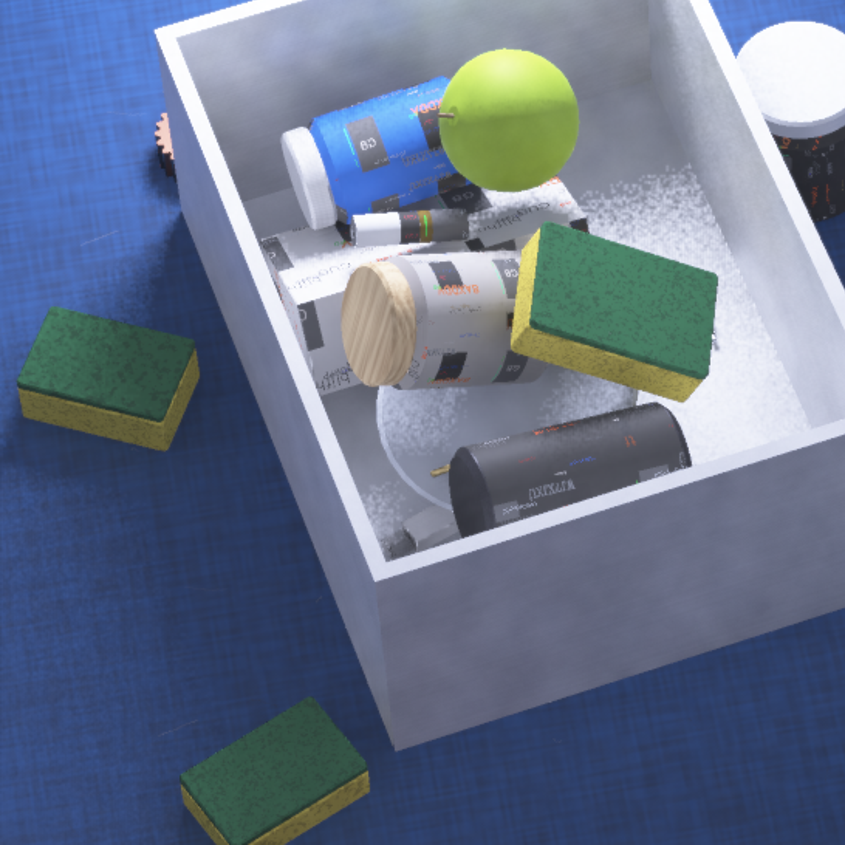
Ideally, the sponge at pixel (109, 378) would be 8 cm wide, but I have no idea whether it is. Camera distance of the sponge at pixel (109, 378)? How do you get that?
Physical span ≈ 6.6 cm
Edges: (94, 434), (121, 323)
Span in pixels = √((121 − 94)² + (434 − 323)²) = 114 px
Focal length ≈ 6100 px
Distance from the camera = focal length × physical span / span in pixels = 6100 × 6.6 / 114 = 353.2 cm
